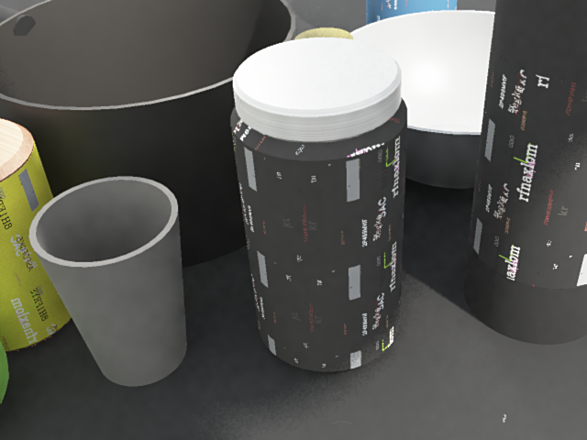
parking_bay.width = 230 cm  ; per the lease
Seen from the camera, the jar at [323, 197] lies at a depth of 28.8 cm.
